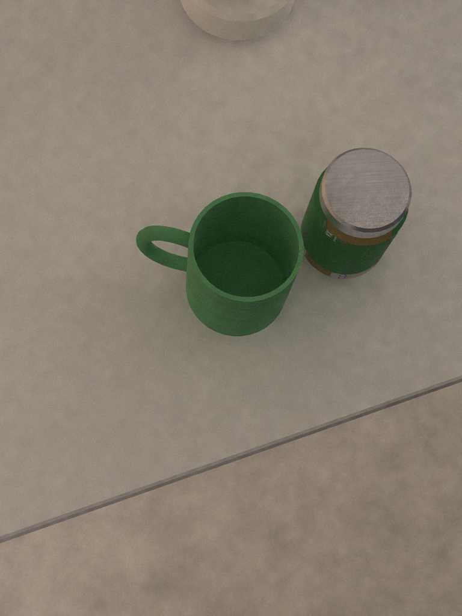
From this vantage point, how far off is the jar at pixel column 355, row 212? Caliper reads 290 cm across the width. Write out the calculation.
290 cm can't be right, so I'll go by the picture.
True size ≈ 6.1 cm
Edge pixels: (311, 196), (398, 230)
Size in the image = √((398 − 311)² + (230 − 196)²) = 93 px
Focal length ≈ 990 px
Depth = focal length × true size / size in the image = 990 × 6.1 / 93 = 64.9 cm
